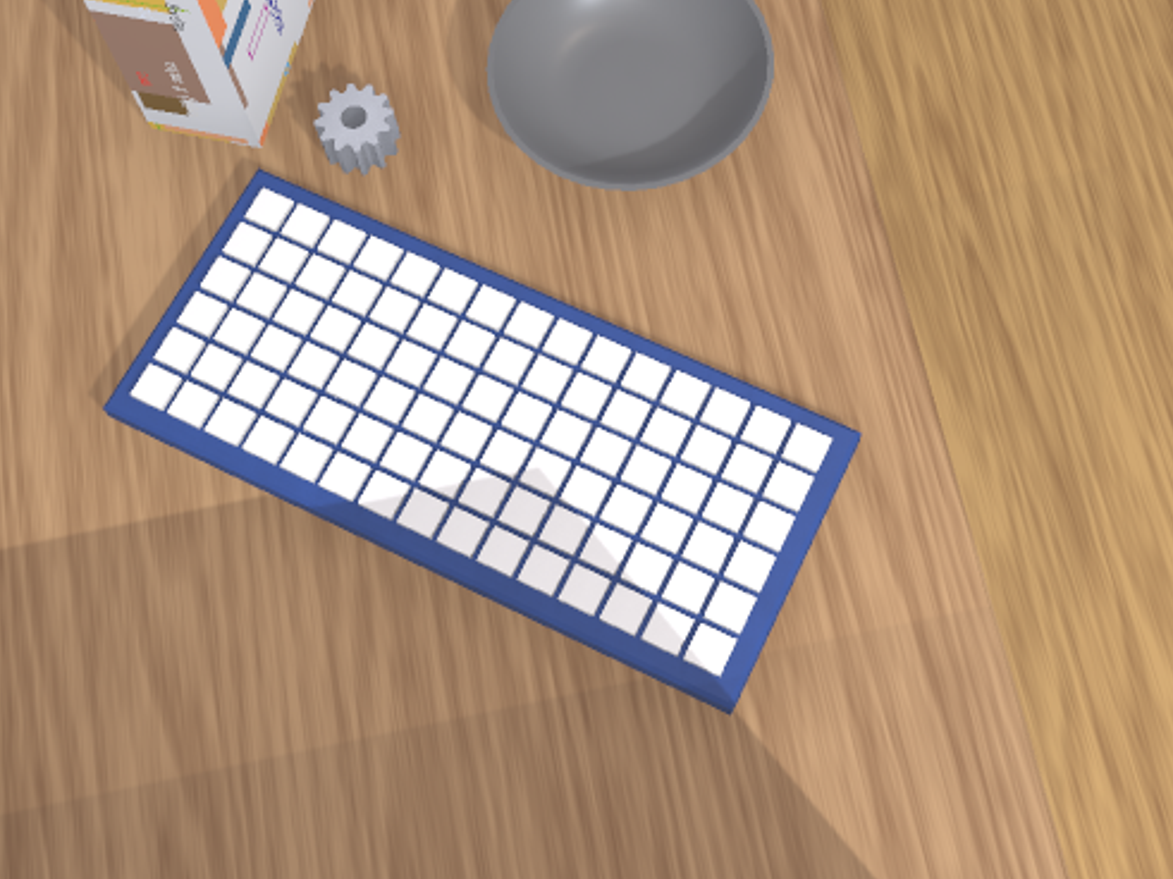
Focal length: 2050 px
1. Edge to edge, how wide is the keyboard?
12.9 cm.
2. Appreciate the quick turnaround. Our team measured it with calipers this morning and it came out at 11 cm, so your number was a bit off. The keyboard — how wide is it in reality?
11 cm.
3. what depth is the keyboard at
74.5 cm.
